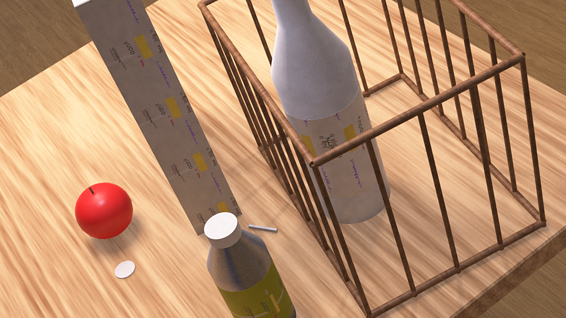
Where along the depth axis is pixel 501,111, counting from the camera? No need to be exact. 81cm
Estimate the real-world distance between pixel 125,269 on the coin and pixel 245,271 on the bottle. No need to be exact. 23cm
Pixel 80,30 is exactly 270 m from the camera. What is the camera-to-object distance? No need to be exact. 270 m can't be right. It looks like about 269cm.
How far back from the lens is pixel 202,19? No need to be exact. 128cm
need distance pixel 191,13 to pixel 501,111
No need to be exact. 61cm
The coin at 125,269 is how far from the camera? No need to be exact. 97cm
